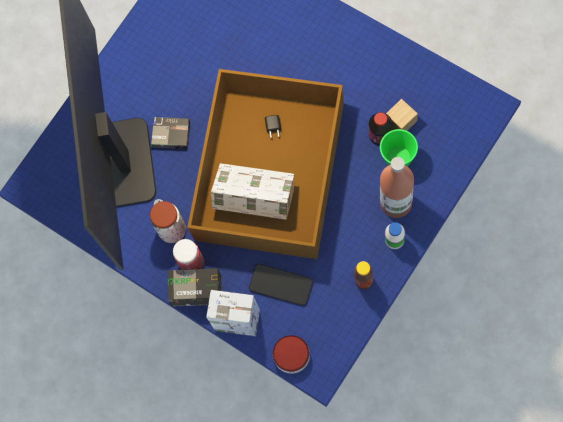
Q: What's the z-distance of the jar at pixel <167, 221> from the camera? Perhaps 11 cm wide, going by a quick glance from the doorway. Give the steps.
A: Actual span ≈ 6.7 cm
Edge pixels: (155, 229), (179, 214)
Apparent span = √((179 − 155)² + (229 − 214)²) = 28 px
Focal length ≈ 1280 px
Depth = focal length × actual span / apparent span = 1280 × 6.7 / 28 = 306.3 cm
